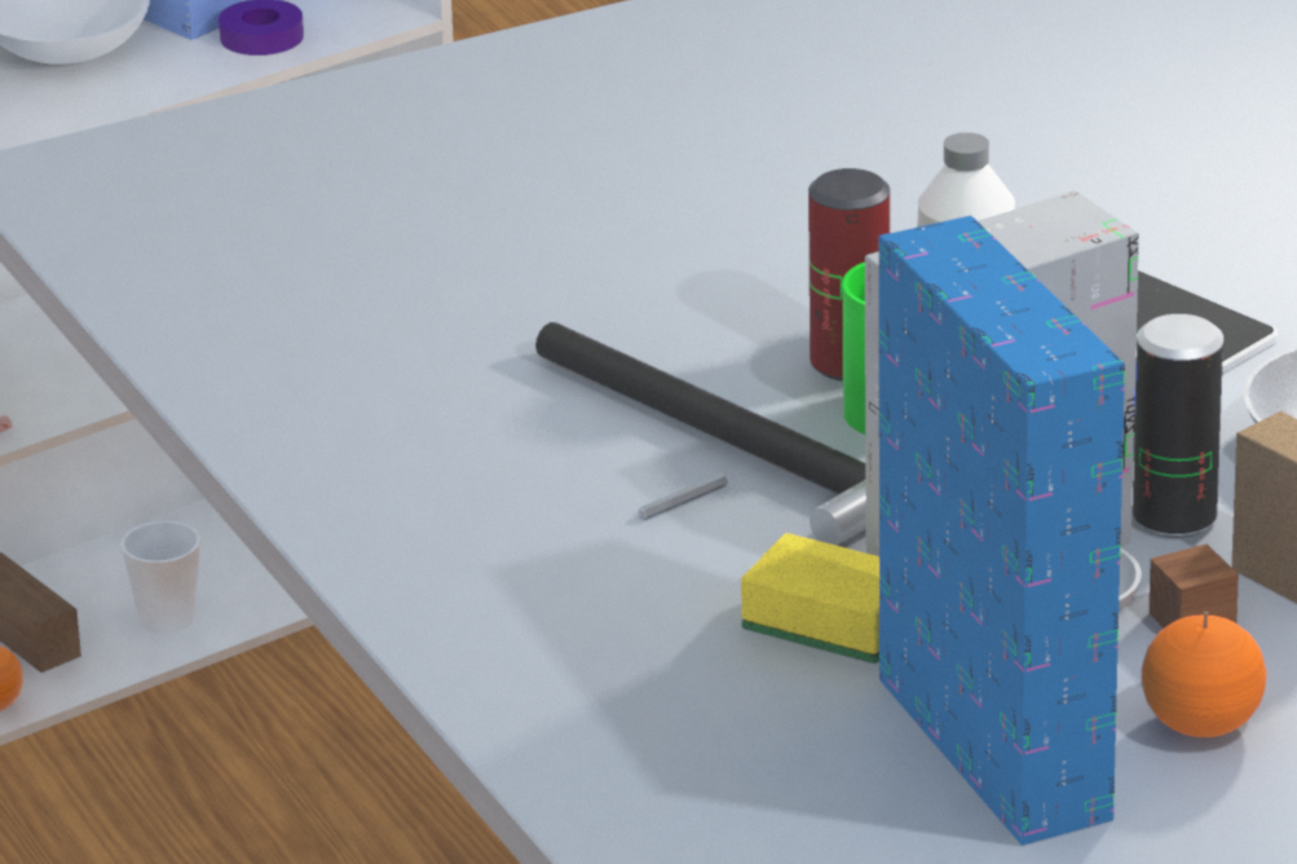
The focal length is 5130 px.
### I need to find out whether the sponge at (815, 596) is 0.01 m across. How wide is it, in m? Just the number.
0.09

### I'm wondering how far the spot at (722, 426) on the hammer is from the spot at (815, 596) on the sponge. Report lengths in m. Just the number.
0.24

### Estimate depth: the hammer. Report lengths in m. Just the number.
3.27

